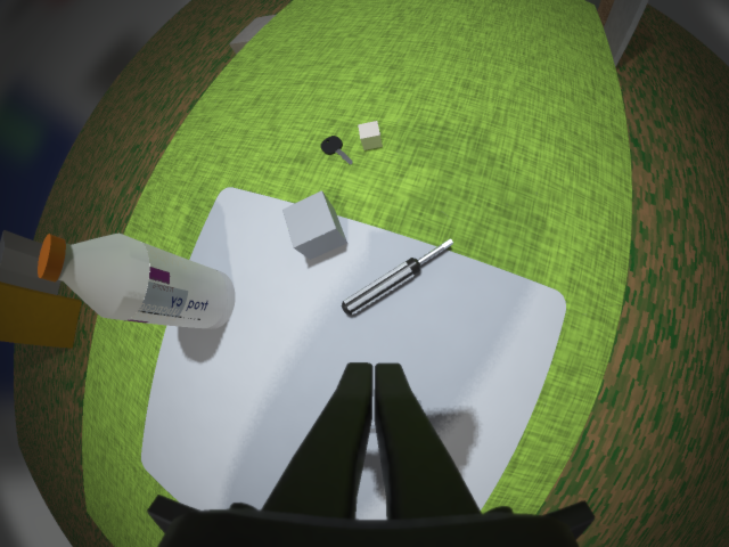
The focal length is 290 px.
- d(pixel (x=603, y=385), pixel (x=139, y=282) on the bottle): 122 cm
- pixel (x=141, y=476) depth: 27 cm
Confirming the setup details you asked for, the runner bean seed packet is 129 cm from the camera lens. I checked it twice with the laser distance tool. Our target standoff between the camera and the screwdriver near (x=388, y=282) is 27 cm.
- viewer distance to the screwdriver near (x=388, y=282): 25 cm
